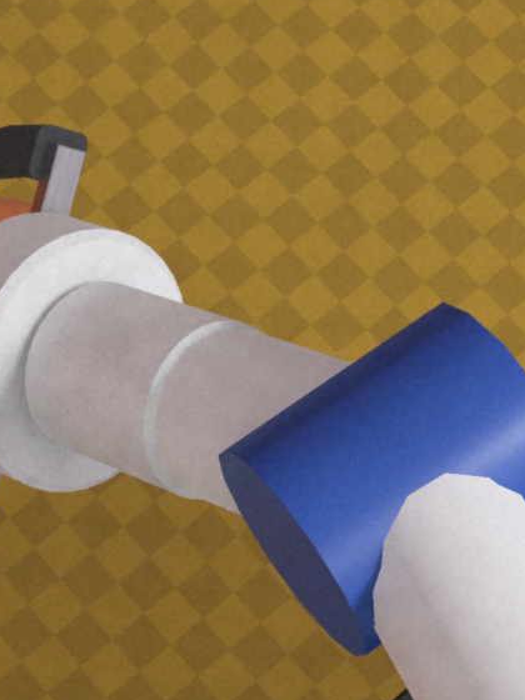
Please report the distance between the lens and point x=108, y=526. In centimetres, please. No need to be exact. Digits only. 195
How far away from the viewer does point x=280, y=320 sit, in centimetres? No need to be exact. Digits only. 202
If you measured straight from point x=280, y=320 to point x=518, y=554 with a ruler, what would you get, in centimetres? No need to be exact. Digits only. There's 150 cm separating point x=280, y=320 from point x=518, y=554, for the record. 150
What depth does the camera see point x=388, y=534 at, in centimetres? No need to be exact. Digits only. 56
